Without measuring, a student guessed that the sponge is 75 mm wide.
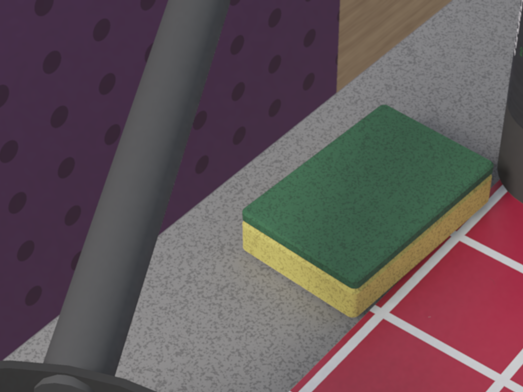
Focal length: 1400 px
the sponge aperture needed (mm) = 68
